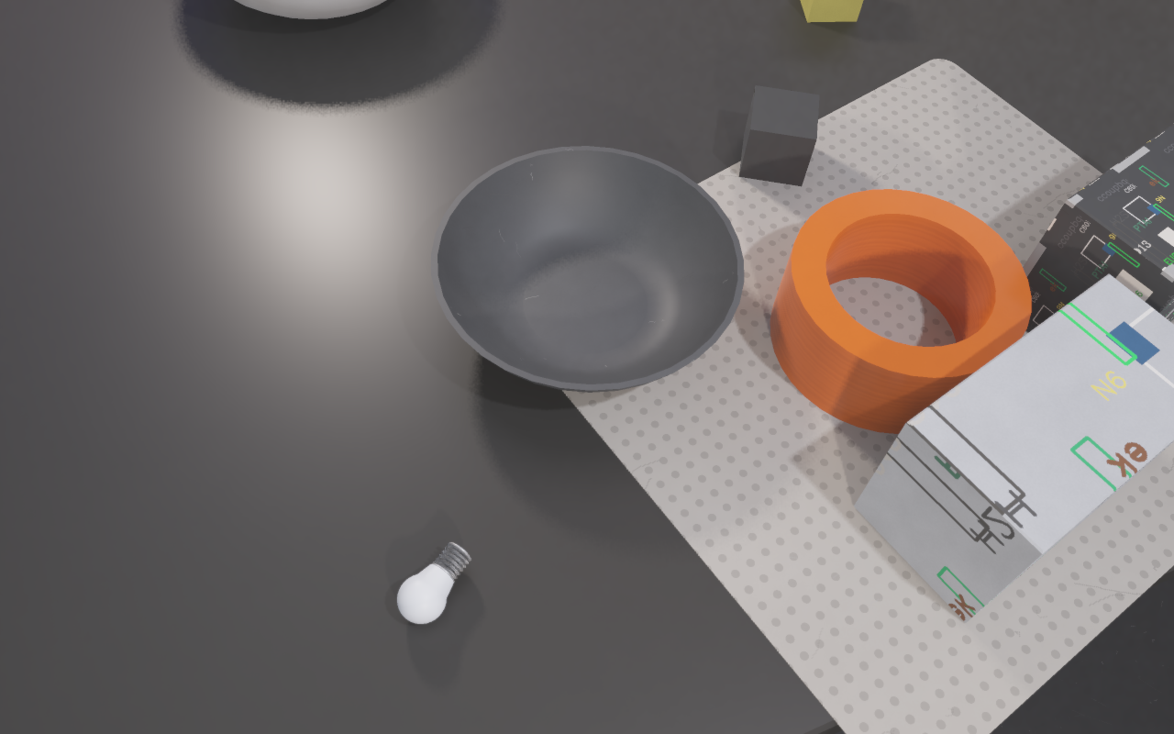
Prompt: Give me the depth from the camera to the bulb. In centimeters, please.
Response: 38.3 cm.

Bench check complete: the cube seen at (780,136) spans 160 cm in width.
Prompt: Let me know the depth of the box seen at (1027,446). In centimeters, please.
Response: The camera is 36.3 cm from the box seen at (1027,446).

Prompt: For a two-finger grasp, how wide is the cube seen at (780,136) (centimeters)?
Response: It looks closer to 3.7 cm, so I'd double-check that 160 cm.

